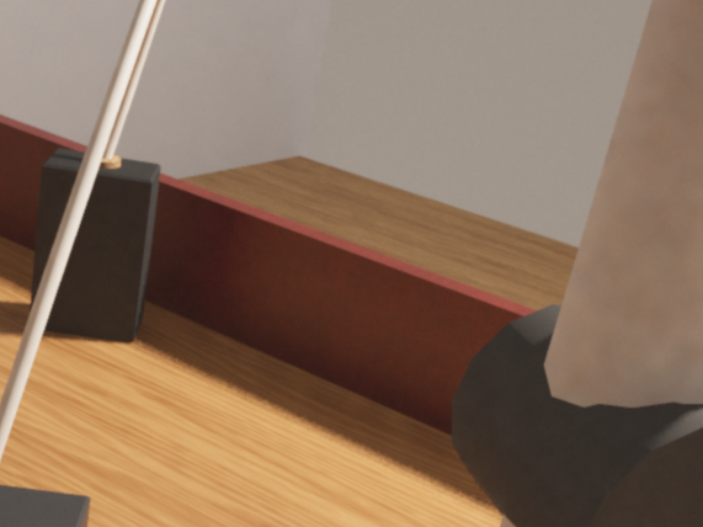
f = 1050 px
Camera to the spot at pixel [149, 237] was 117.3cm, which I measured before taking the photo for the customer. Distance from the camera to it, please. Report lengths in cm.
The camera is 117.3 centimetres from the spot at pixel [149, 237].
